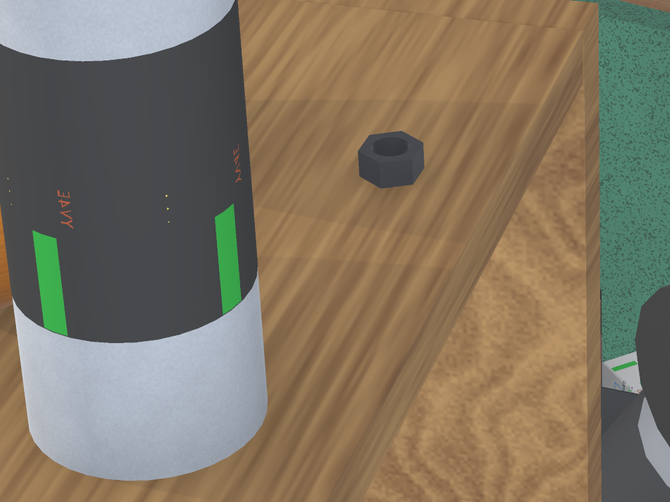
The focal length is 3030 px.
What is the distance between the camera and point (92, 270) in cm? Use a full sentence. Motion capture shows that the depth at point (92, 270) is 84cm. The depth of point (92, 270) is 84 cm.
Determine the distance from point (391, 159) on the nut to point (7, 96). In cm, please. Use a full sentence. In the real scene, point (391, 159) on the nut and point (7, 96) are separated by 21.2 cm, point to point.
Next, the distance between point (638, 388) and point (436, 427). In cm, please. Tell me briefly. Straight-line distance, point (638, 388) to point (436, 427): 77 cm.
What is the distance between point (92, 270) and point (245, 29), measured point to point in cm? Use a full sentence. Between point (92, 270) and point (245, 29), the distance is 28.8 cm.
